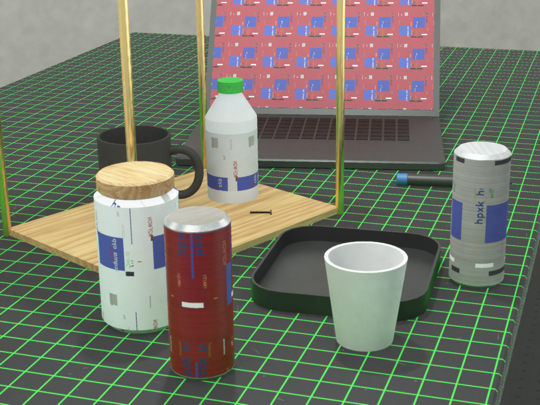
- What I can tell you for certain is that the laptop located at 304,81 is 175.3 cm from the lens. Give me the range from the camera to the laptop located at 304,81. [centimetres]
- The camera is 175.3 cm from the laptop located at 304,81.
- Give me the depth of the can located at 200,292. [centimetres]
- The depth is 90.2 cm.
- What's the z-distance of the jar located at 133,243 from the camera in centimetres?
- 98.6 cm from the camera.
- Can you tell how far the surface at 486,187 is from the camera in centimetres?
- The camera is 107 cm from the surface at 486,187.
